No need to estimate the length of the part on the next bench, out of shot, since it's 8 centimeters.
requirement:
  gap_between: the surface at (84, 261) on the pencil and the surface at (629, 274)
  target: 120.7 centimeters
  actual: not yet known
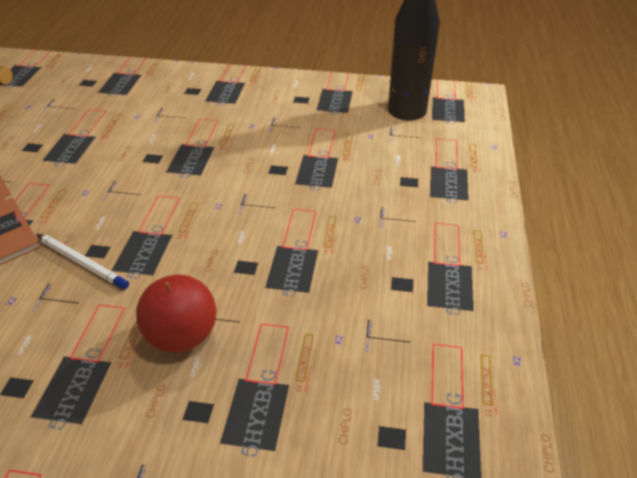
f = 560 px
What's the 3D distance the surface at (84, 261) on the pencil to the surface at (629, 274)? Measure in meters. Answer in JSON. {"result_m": 1.53}
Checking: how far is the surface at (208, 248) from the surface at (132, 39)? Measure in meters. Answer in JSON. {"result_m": 2.361}
